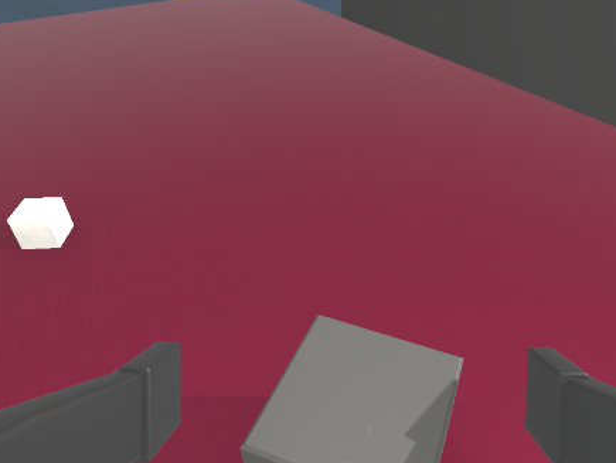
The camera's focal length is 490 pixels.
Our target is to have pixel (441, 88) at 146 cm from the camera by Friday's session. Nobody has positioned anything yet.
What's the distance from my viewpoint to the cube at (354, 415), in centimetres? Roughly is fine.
14 cm
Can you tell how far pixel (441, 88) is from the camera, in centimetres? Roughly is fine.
46 cm
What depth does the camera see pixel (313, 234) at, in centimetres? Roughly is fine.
29 cm
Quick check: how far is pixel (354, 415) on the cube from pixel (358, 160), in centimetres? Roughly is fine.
24 cm
